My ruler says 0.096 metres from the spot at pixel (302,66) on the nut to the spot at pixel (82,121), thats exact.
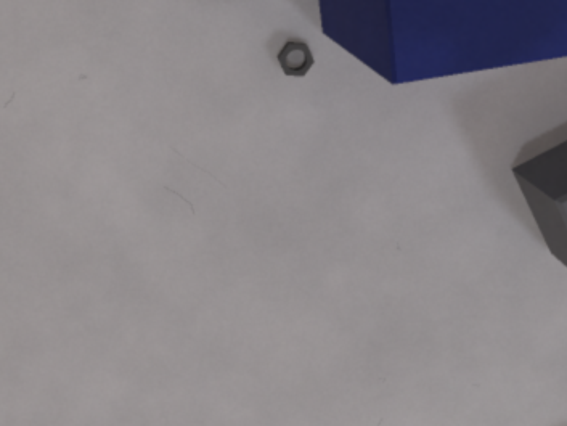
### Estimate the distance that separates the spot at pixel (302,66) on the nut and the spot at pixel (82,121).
0.096 metres

